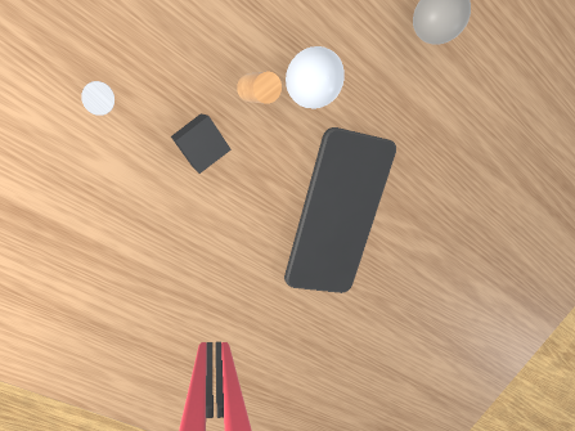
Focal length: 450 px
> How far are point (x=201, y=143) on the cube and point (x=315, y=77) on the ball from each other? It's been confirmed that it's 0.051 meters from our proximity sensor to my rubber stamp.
About 0.092 meters.
